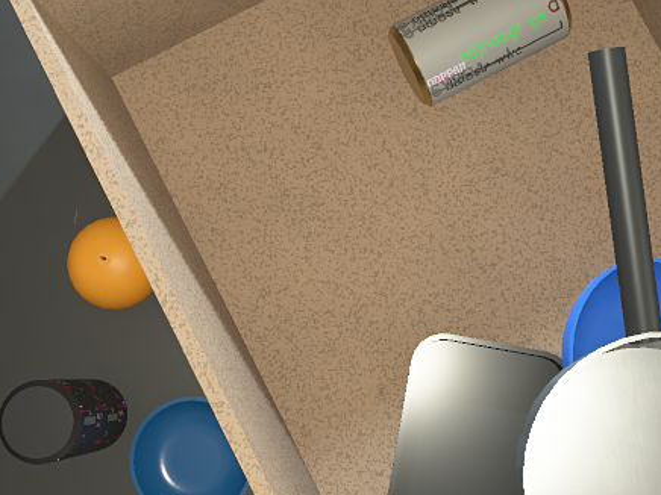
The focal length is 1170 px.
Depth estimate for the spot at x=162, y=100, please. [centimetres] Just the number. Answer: 90
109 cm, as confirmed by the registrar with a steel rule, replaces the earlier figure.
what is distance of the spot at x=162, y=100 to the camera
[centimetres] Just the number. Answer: 109
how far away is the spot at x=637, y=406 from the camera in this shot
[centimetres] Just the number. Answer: 92
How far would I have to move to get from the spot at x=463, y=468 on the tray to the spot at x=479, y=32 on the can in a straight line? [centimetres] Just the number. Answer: 38
